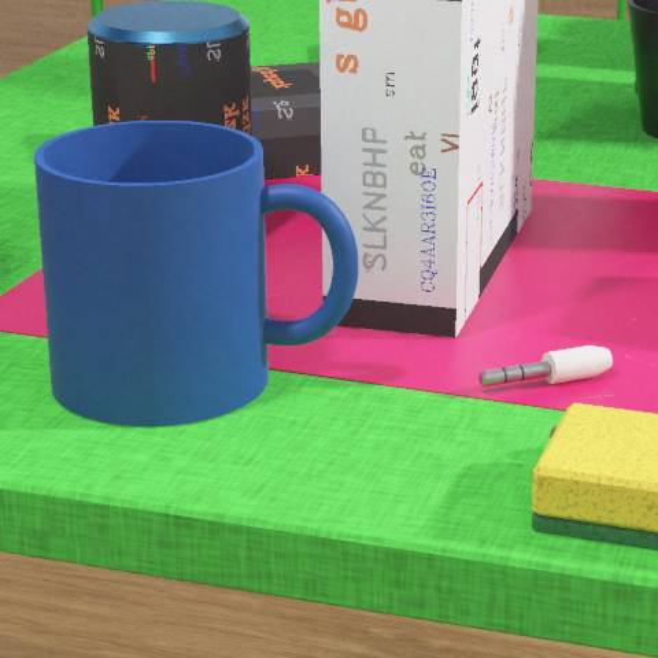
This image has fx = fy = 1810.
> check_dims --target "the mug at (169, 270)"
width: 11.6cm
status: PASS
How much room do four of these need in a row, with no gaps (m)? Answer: 0.464m
